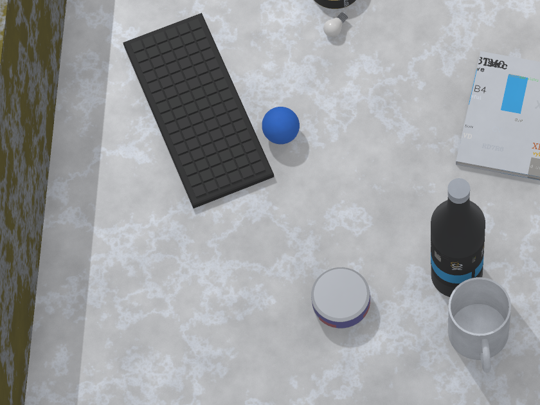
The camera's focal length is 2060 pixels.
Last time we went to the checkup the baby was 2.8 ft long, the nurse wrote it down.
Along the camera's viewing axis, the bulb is 10.4 ft out.
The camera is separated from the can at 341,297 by 9.7 ft.
